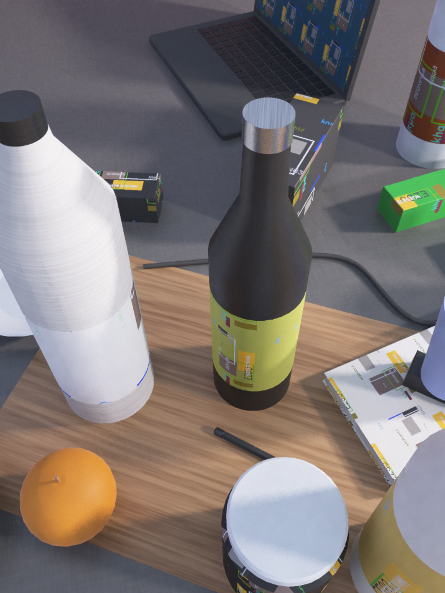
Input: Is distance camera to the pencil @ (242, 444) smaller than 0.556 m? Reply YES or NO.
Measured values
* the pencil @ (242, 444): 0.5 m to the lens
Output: YES
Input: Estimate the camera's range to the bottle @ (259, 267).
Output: 0.372 m
